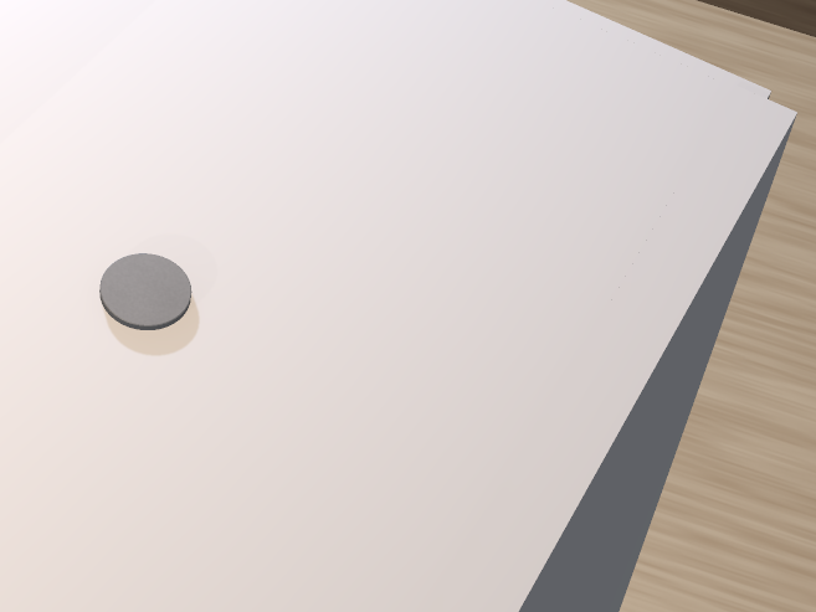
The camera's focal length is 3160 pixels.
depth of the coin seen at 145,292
719 millimeters.
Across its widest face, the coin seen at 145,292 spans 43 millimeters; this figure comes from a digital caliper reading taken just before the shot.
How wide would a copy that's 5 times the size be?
215 millimeters.
